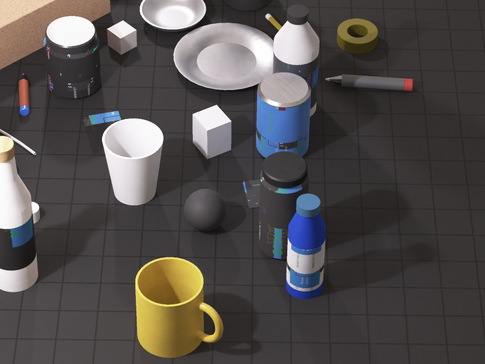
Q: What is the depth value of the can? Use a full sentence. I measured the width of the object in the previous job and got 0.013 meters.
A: The distance from the camera to the can is 2.52 meters.
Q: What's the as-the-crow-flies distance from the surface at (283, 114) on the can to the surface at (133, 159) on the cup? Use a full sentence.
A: The Euclidean distance from the surface at (283, 114) on the can to the surface at (133, 159) on the cup measures 0.22 meters.
